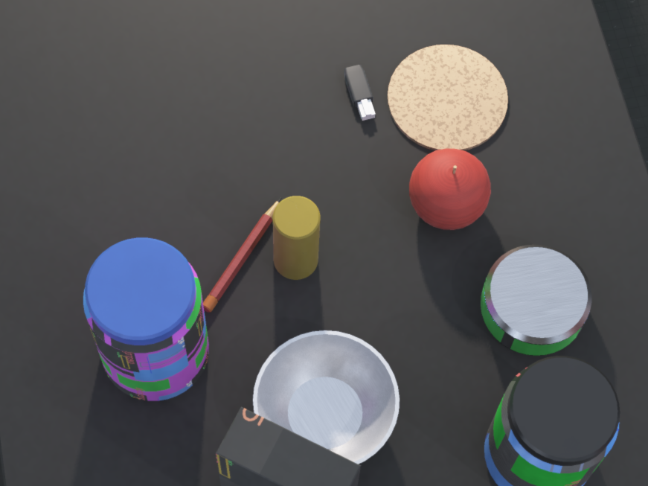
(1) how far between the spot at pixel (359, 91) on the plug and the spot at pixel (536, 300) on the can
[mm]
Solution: 242 mm
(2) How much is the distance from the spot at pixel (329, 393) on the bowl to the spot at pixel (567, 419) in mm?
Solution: 209 mm
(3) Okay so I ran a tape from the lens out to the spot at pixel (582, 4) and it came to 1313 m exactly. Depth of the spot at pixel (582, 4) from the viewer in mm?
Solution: 1313 m can't be right. It looks like about 1313 mm.
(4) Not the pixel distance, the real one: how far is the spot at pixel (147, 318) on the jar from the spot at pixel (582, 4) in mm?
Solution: 521 mm
